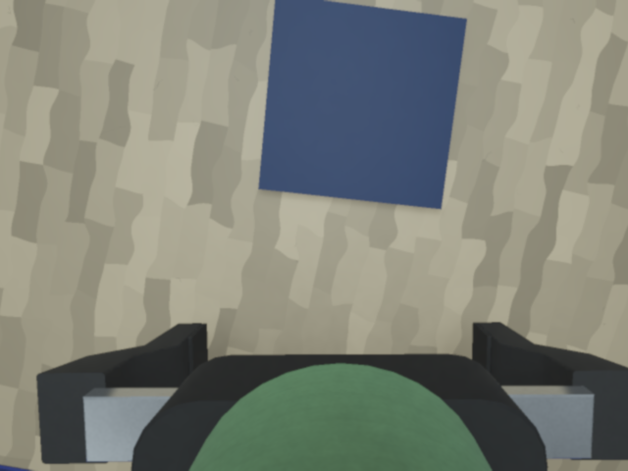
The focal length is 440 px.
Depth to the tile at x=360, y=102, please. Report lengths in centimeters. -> I'd say 19.2 centimetres.
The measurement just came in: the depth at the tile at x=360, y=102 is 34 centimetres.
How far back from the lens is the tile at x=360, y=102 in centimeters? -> You said it's 34 centimetres.
